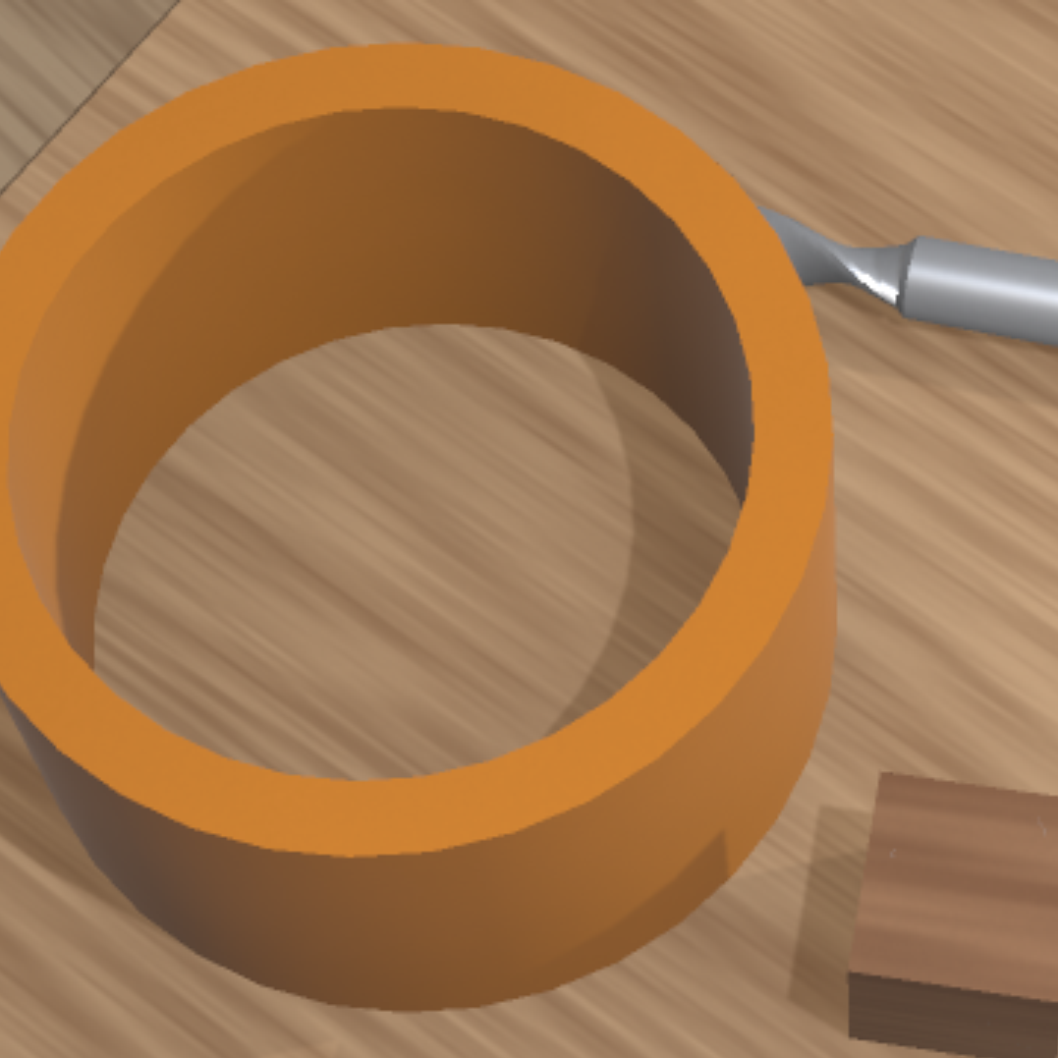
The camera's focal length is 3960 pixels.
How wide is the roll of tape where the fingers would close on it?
90 millimetres.
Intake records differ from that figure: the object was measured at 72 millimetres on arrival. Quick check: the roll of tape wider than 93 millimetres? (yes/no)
No.
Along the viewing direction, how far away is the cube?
323 millimetres.
